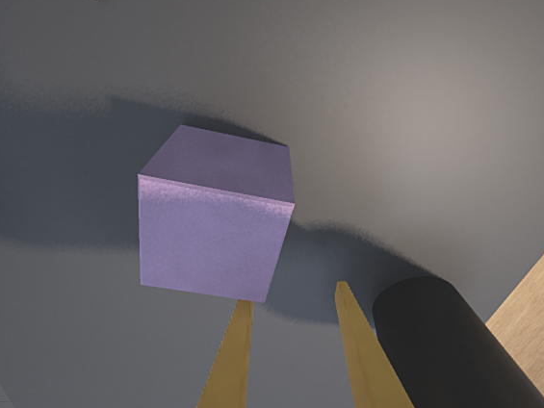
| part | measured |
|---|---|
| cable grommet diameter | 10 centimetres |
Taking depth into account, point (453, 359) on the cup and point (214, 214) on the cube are 11.3 centimetres apart.
